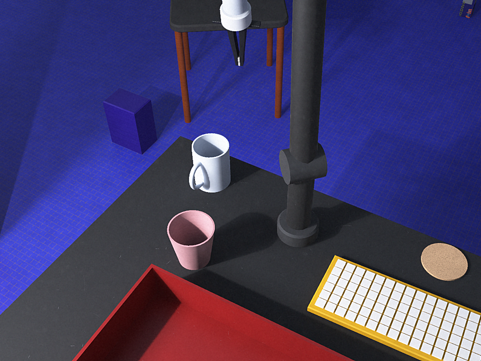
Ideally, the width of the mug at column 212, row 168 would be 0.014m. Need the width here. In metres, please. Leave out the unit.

0.077

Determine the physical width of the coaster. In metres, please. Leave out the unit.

0.085

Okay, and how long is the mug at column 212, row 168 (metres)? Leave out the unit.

0.124

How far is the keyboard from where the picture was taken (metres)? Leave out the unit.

1.011

